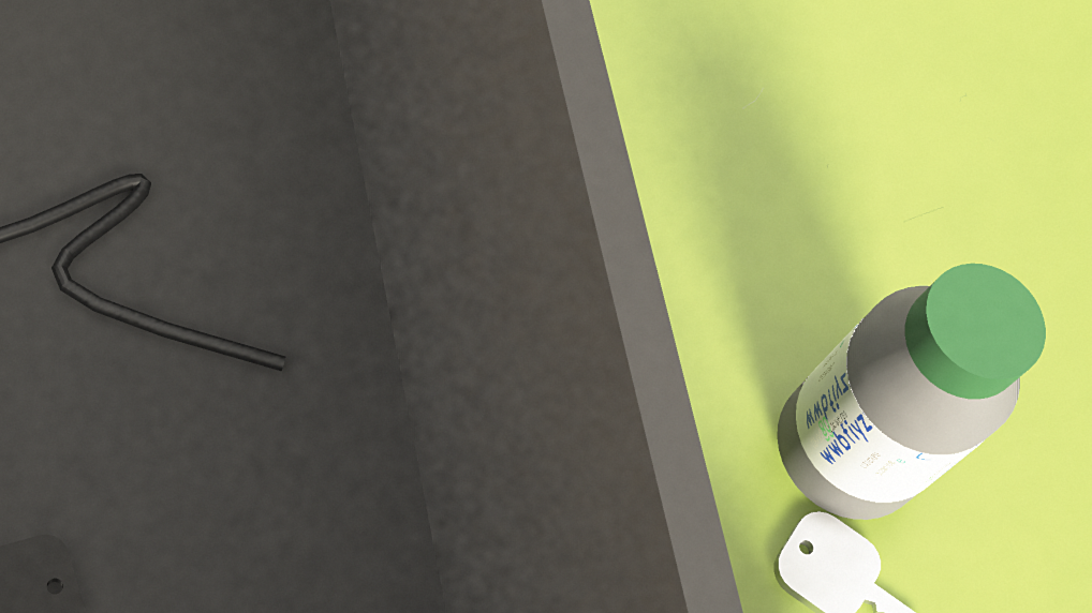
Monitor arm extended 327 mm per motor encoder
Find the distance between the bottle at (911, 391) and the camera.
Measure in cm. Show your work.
Actual size ≈ 4.1 cm
Endpoints: (856, 325), (969, 451)
Size in pixels = √((969 − 856)² + (451 − 325)²) = 169 px
Focal length ≈ 2070 px
Depth = focal length × actual size / size in pixels = 2070 × 4.1 / 169 = 50.2 cm
